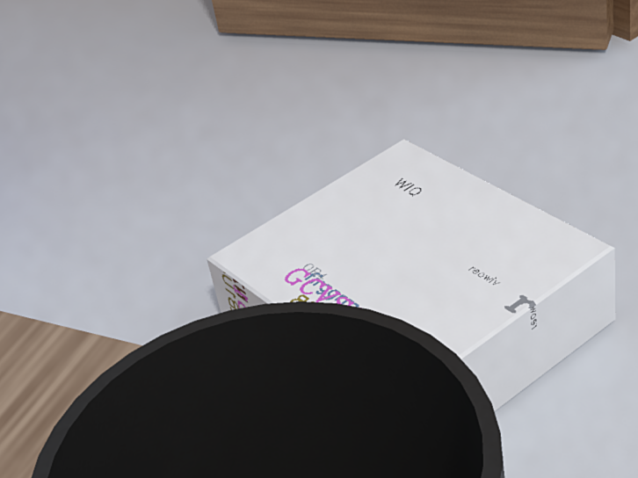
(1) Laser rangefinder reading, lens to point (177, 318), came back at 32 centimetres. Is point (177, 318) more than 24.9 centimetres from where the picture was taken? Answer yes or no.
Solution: yes
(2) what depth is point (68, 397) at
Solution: 30.2 centimetres
